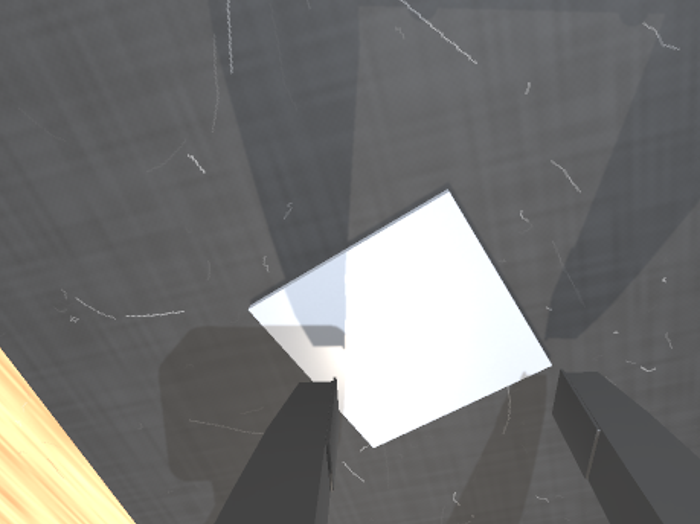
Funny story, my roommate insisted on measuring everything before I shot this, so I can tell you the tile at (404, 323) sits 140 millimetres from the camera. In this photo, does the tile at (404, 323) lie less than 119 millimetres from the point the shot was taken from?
No

